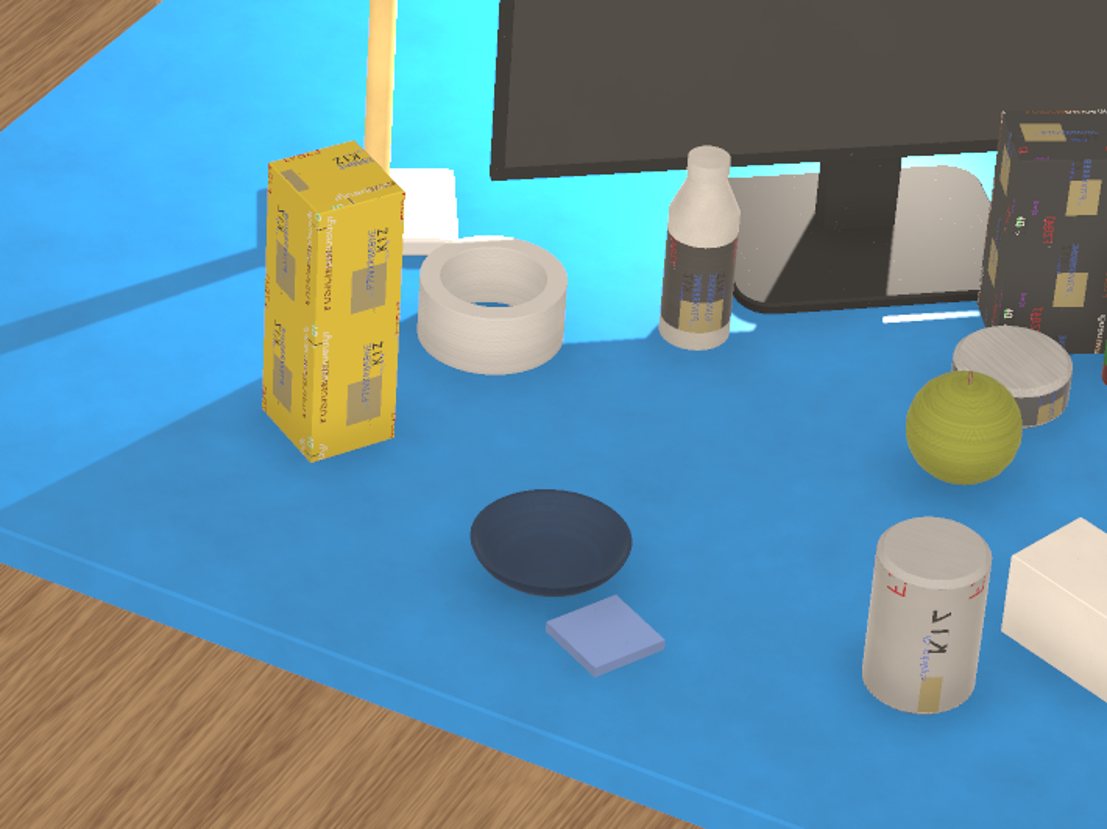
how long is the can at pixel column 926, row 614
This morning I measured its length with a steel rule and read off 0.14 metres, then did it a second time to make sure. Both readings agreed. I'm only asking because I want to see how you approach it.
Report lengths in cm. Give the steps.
Actual size ≈ 14.0 cm, as given
No estimate is needed, so the answer is 14.0 cm.
